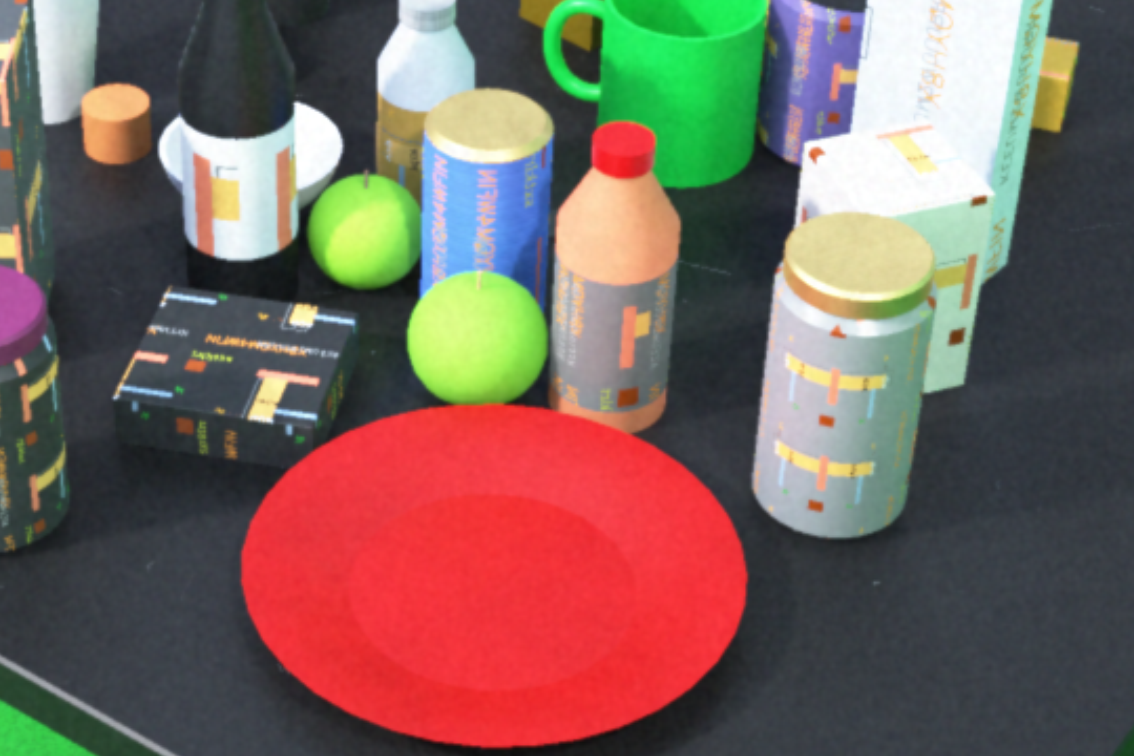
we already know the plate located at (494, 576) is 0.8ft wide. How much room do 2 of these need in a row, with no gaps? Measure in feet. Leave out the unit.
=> 1.6
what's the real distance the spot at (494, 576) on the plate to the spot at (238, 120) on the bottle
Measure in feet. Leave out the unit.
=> 0.9
